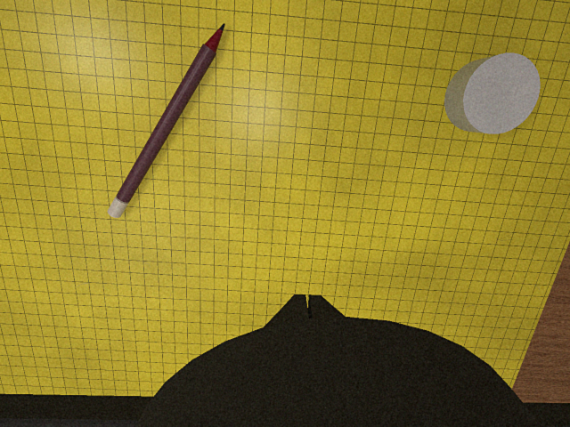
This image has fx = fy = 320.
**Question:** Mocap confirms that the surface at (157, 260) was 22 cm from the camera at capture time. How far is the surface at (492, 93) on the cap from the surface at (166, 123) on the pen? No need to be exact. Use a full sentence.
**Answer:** The distance from the surface at (492, 93) on the cap to the surface at (166, 123) on the pen is 18 cm.

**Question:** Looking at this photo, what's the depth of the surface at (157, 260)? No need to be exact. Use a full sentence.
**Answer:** The distance between the lens and the surface at (157, 260) is 22 cm.

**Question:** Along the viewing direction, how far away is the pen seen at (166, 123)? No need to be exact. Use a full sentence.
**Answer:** In camera coordinates, the pen seen at (166, 123) has a depth of 18 cm.

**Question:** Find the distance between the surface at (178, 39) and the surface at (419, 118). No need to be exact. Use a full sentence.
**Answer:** In the real scene, the surface at (178, 39) and the surface at (419, 118) are separated by 15 cm, point to point.

